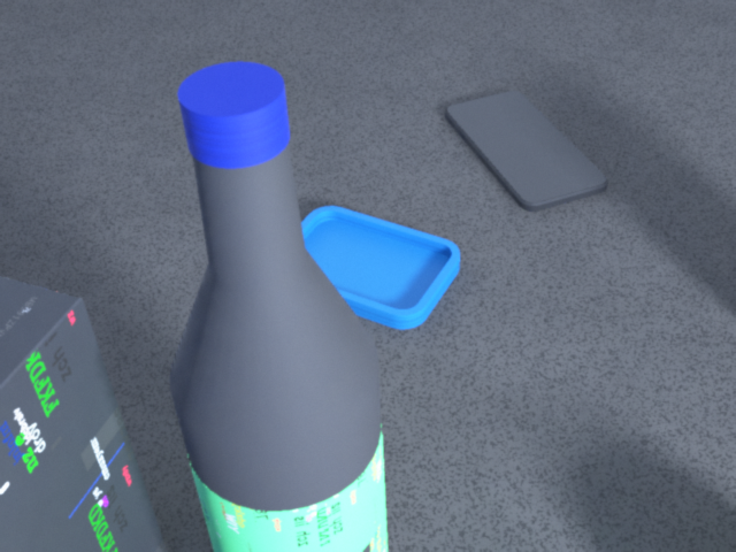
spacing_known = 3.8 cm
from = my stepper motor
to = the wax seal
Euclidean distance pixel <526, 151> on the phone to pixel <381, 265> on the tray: 17 cm
